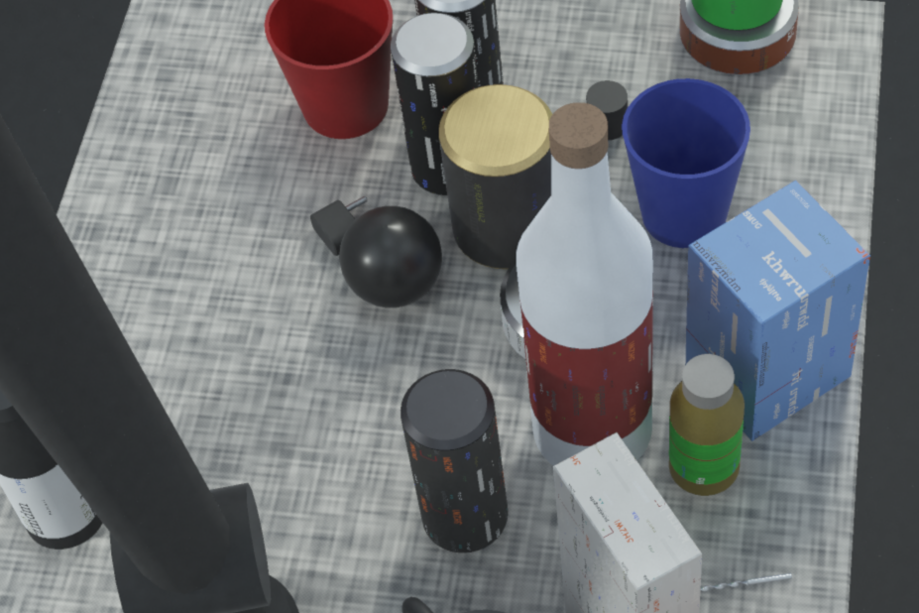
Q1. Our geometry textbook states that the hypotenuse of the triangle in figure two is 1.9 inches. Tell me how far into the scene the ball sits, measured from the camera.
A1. 49.2 inches.

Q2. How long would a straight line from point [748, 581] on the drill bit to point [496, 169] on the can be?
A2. 11.7 inches.

